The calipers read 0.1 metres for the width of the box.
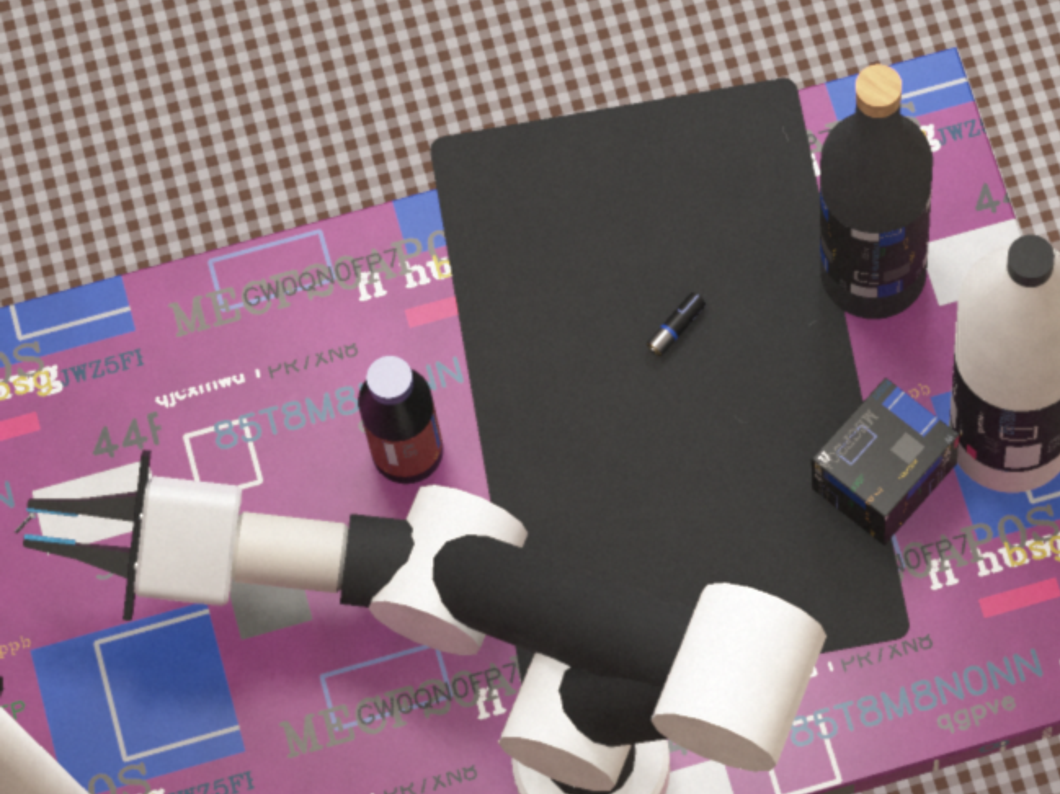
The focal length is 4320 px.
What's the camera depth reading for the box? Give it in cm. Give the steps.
Real span ≈ 10.0 cm (from the question)
Edge pixels: (841, 510), (928, 411)
Apparent span = √((928 − 841)² + (510 − 411)²) = 132 px
Distance from the camera = focal length × real span ÷ apparent span = 4320 × 10.0 ÷ 132 = 327.3 cm
